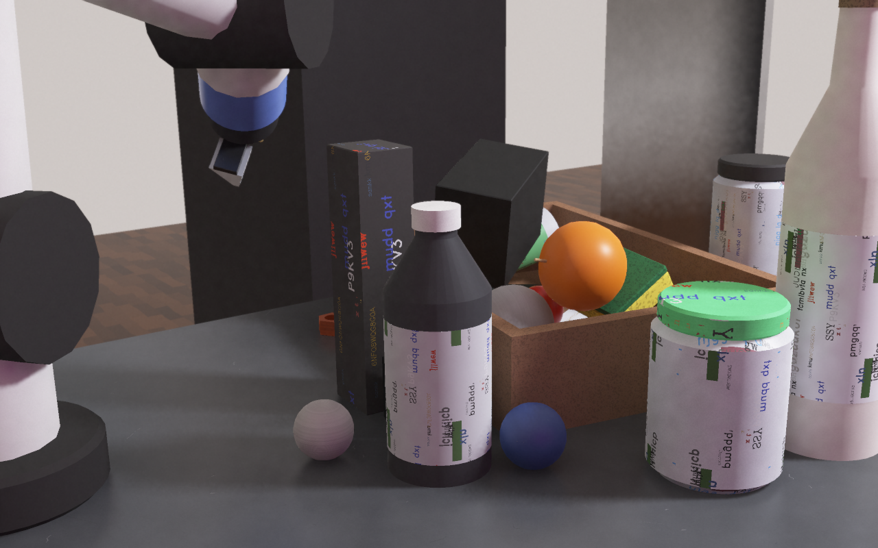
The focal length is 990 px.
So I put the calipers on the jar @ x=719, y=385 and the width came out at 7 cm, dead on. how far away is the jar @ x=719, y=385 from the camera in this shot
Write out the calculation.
True size = 7.0 cm (from the question)
Opposite edges: (648, 381), (789, 393)
Size in pixels = sqrt((789 - 648)^2 + (393 - 381)^2) = 142 px
Depth = focal length * true size / size in pixels = 990 * 7.0 / 142 = 48.8 cm
